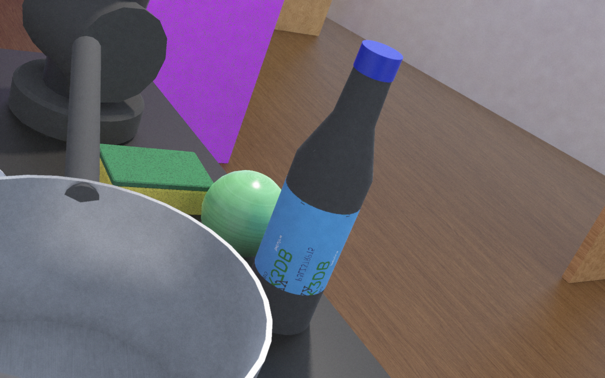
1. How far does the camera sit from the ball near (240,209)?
644 millimeters.
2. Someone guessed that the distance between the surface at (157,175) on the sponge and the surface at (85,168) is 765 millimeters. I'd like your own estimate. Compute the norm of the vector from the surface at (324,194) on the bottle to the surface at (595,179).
3135 millimeters.
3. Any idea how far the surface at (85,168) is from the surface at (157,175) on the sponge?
197 millimeters.
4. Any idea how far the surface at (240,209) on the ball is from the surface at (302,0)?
3163 millimeters.
